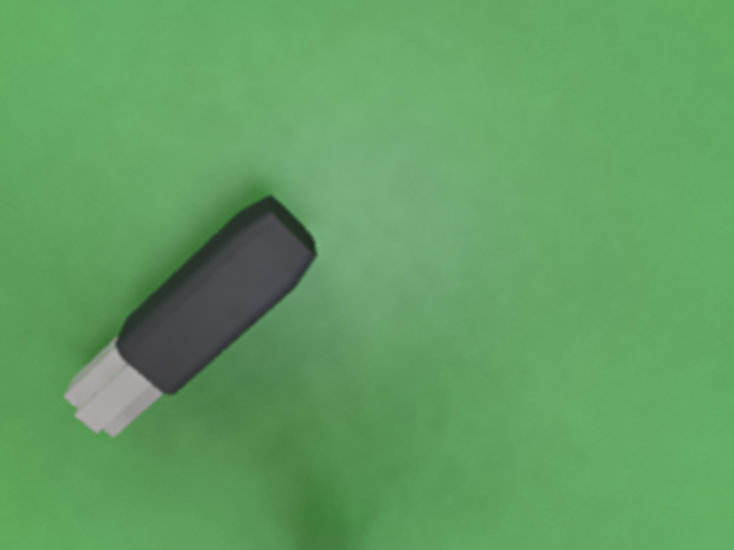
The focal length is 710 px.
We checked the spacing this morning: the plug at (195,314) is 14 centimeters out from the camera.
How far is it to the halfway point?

7 centimeters

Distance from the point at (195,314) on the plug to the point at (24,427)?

about 6.3 centimeters

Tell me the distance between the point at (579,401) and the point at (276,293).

about 8.3 centimeters

